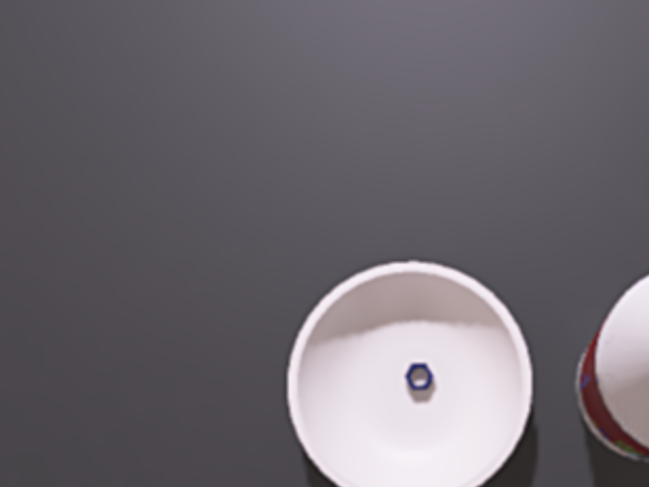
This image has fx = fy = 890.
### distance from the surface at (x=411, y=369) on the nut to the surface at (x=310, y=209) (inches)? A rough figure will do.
I get 3 inches.

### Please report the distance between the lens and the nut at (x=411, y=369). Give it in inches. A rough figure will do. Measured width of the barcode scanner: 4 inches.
About 13 inches.

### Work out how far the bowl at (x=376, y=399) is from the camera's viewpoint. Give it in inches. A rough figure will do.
13 inches, roughly.

